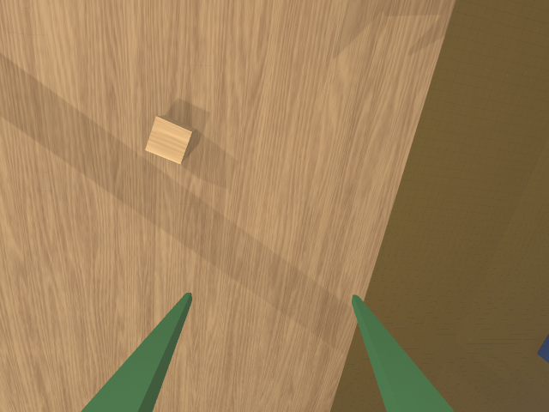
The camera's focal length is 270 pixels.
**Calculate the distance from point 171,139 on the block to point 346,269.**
About 12.6 inches

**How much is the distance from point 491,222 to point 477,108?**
About 21.4 inches

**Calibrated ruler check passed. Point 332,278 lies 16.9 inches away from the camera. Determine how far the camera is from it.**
16.9 inches

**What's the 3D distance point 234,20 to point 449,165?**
About 44 inches

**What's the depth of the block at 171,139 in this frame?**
About 11.4 inches

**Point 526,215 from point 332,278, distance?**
About 53.7 inches

